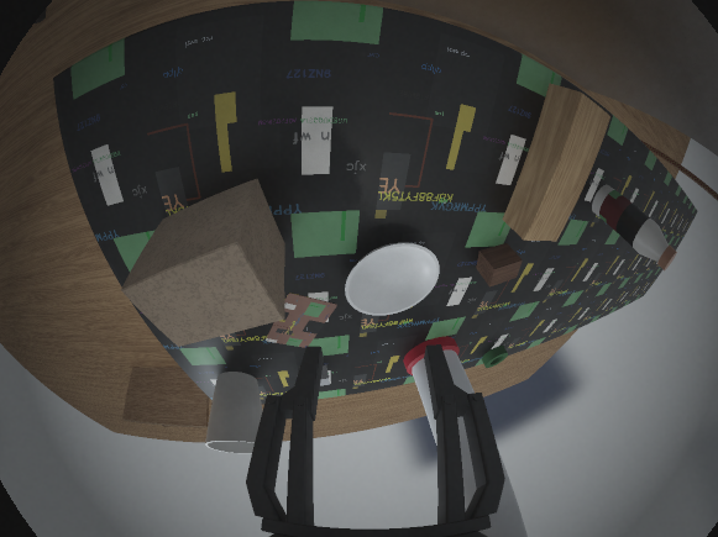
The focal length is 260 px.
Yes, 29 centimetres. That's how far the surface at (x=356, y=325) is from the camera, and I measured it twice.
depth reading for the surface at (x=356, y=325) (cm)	29
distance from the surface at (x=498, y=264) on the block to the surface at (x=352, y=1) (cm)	97
